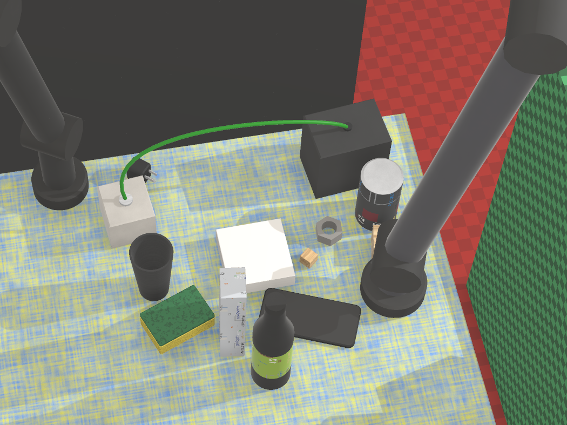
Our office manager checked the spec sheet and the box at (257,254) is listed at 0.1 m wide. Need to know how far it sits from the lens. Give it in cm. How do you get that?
Physical span ≈ 10.0 cm (from the question)
Opposite edges: (221, 262), (288, 251)
Apparent span = √((288 − 221)² + (262 − 251)²) = 68 px
Focal length ≈ 1510 px
Depth = focal length × physical span / apparent span = 1510 × 10.0 / 68 = 222.1 cm
